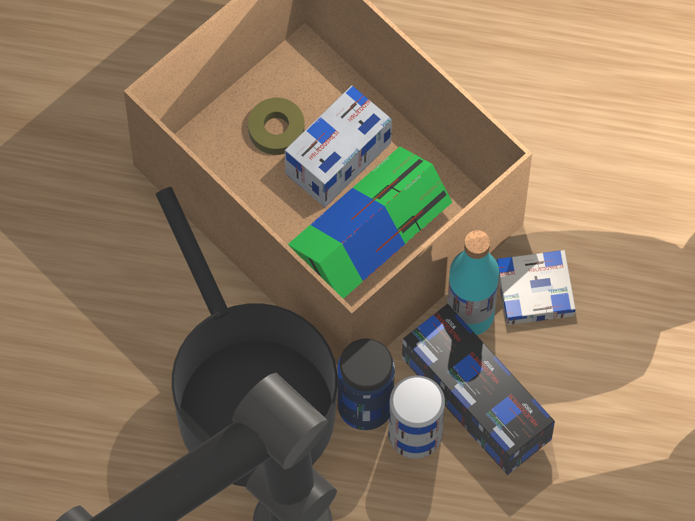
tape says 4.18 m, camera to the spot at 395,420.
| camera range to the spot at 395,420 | 4.18 m. |
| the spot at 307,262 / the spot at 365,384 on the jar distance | 0.22 m. |
